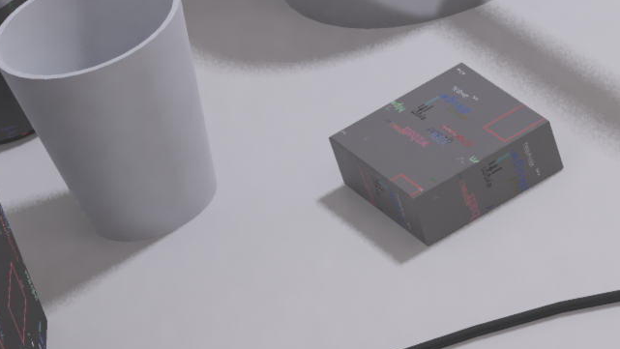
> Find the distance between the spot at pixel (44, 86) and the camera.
Approximately 1.86 meters.
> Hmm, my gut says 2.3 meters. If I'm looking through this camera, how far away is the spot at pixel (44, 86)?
Approximately 1.86 meters.
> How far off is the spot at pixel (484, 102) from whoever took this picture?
Approximately 1.88 meters.
